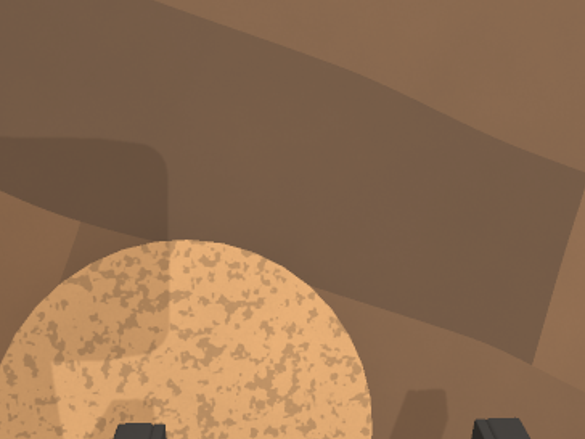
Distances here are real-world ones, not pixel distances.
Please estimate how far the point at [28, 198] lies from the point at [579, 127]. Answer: 15.2 cm
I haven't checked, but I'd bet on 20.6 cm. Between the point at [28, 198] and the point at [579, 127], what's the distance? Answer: 15.2 cm
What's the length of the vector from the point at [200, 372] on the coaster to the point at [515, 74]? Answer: 11.9 cm
